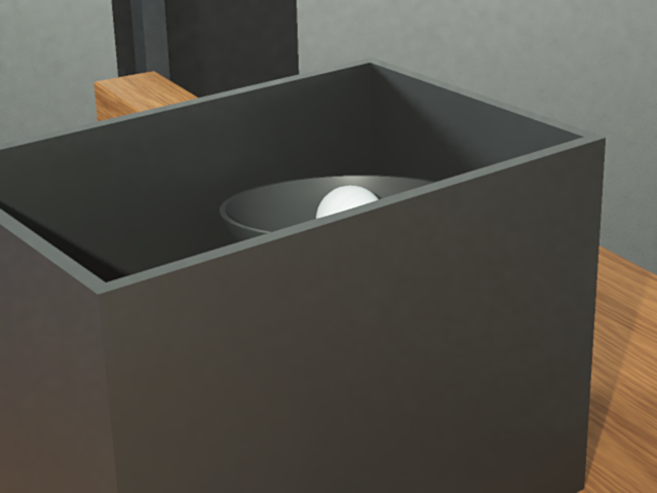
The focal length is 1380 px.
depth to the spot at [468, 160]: 813 millimeters
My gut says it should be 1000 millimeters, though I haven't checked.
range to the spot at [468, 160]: 813 millimeters
